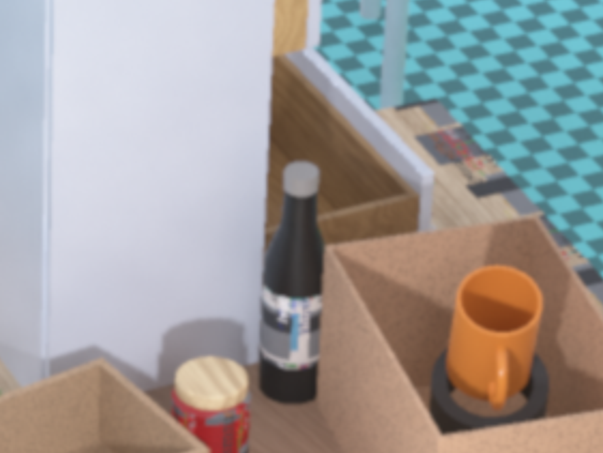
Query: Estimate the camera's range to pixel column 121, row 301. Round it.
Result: approximately 3.9 m
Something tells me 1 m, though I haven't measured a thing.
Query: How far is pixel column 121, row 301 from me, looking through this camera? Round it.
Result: approximately 3.9 m
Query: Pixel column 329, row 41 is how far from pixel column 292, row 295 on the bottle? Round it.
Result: approximately 1.8 m
